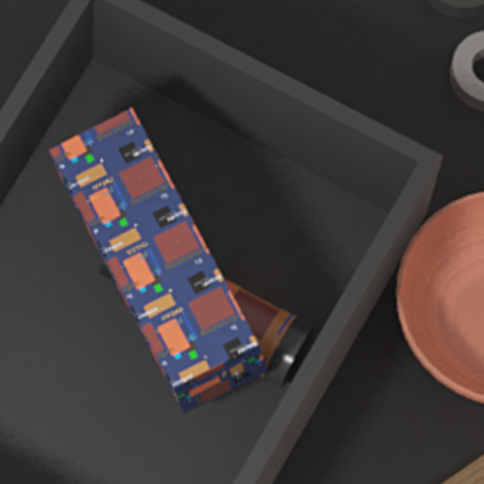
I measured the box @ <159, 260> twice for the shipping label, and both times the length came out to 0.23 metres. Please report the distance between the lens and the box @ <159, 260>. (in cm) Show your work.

Actual span = 23.0 cm (given)
Edge pixels: (91, 129), (226, 389)
Span in the image = √((226 - 91)² + (389 - 129)²) = 293 px
Focal length ≈ 3160 px
Depth = focal length × actual span / span in the image = 3160 × 23.0 / 293 = 248.1 cm
